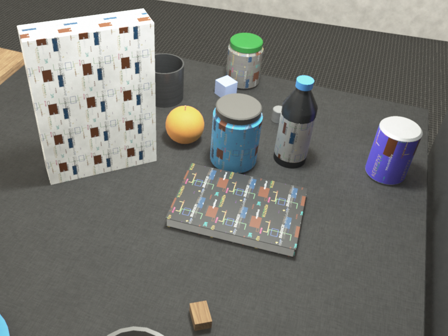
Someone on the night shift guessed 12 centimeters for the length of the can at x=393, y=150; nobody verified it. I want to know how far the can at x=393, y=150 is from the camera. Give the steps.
Actual span ≈ 12.6 cm
Edges: (382, 183), (404, 117)
Span in pixels = √((404 - 382)² + (183 - 117)²) = 70 px
Focal length ≈ 520 px
Depth = focal length × actual span / span in pixels = 520 × 12.6 / 70 = 93.6 cm
